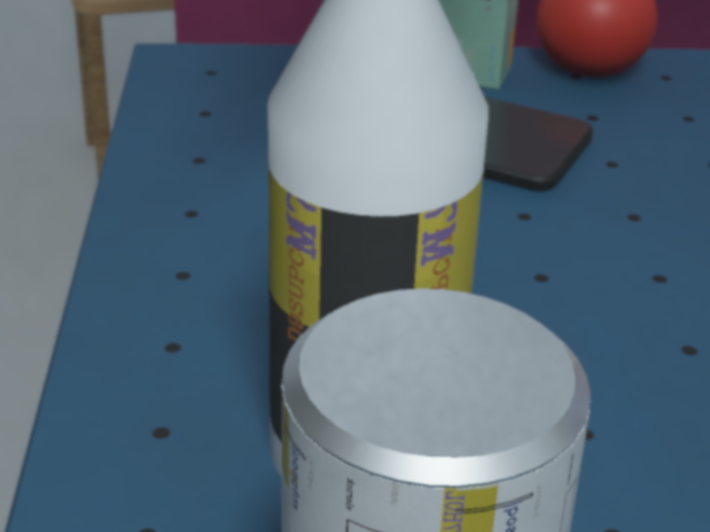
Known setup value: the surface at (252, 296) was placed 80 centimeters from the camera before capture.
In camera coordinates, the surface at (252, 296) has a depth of 80 centimeters.
